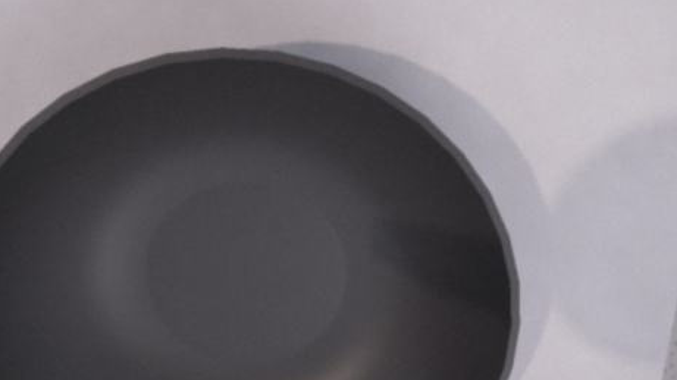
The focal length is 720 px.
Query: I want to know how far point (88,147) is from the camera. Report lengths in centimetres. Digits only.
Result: 24.4
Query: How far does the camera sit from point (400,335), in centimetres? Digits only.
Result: 28.6
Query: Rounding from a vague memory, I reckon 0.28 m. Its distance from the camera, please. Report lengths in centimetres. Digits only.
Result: 28.6
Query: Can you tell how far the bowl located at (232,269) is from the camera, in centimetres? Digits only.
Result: 28.3
